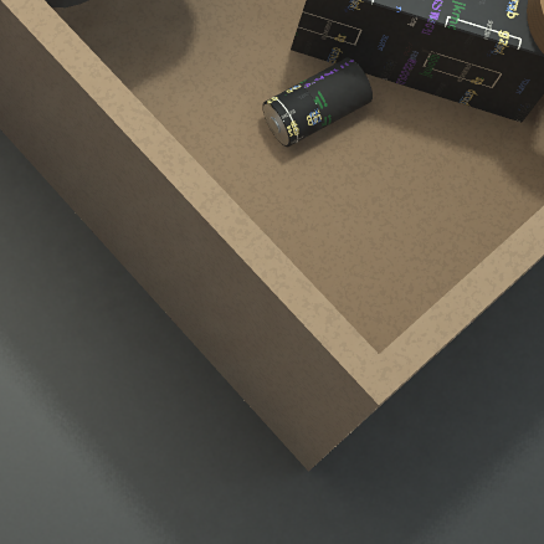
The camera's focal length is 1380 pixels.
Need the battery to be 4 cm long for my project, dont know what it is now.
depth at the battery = 69 cm
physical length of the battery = 5 cm
